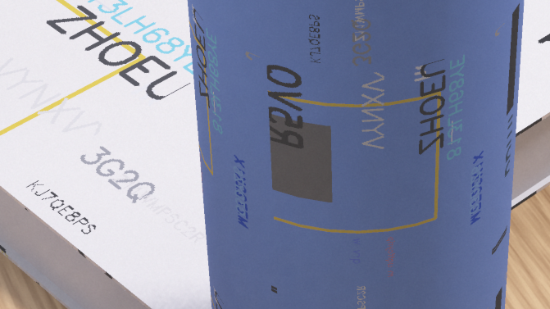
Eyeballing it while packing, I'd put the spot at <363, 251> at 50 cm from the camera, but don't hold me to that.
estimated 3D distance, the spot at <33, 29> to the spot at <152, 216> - 7.4 cm
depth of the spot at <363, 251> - 29.3 cm
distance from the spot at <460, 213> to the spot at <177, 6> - 16.5 cm
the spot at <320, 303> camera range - 30.2 cm
